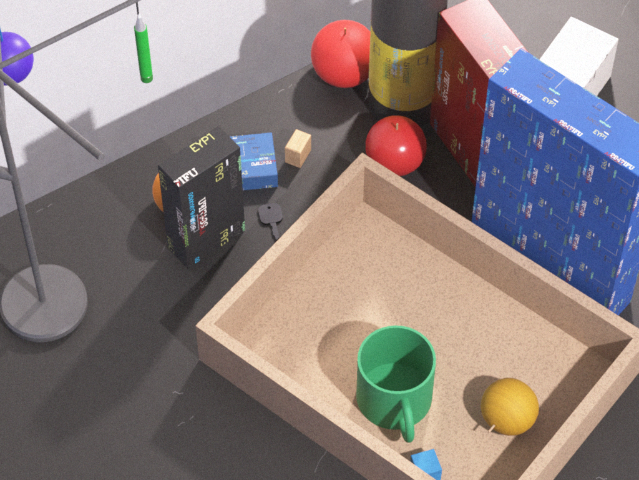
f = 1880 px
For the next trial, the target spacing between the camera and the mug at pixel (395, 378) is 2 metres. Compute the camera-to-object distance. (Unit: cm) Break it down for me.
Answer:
Physical span ≈ 8.3 cm
Endpoints: (357, 379), (433, 387)
Span in the image = √((433 − 357)² + (387 − 379)²) = 76 px
Depth = focal length × physical span ÷ span in the image = 1880 × 8.3 ÷ 76 = 205.3 cm
